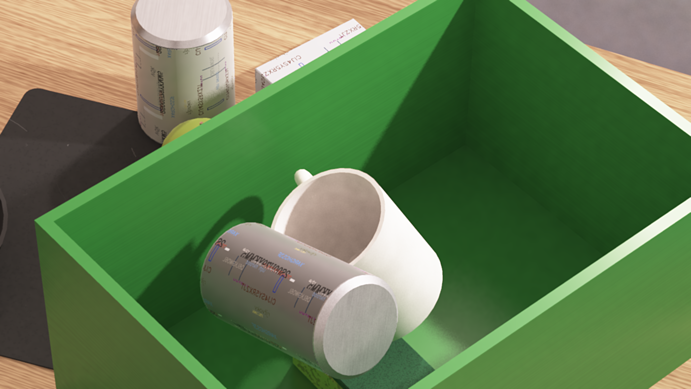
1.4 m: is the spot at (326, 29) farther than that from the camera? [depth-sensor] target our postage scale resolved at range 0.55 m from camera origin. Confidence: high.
yes
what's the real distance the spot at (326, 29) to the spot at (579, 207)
0.3 m
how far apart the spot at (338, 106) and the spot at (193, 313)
0.2 m
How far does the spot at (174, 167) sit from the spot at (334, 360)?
0.2 m
